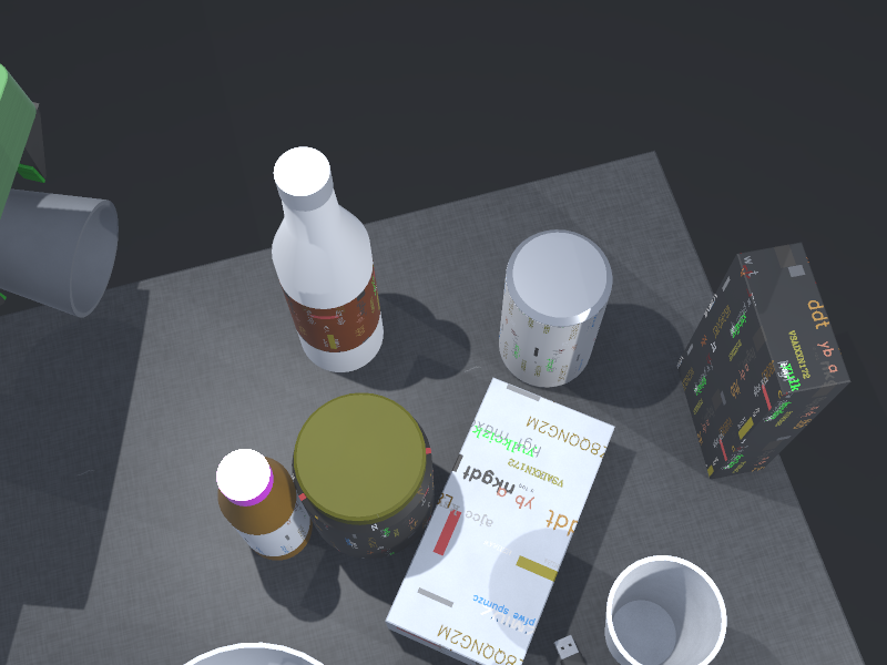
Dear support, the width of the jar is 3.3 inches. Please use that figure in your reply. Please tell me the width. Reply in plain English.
The answer is 3.3 inches.
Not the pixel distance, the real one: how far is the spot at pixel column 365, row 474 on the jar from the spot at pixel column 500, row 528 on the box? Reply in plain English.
4.3 inches
